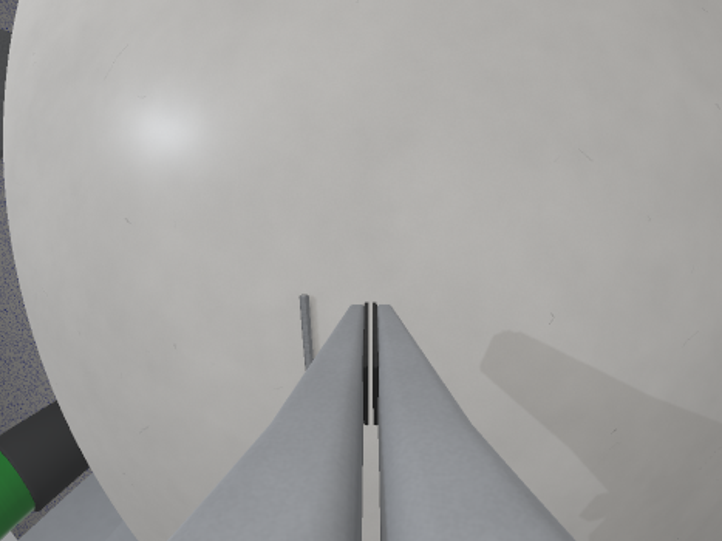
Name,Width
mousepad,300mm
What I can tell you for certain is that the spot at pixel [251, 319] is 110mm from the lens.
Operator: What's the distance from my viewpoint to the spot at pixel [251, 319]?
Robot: 110mm
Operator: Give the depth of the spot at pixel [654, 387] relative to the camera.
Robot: around 96mm
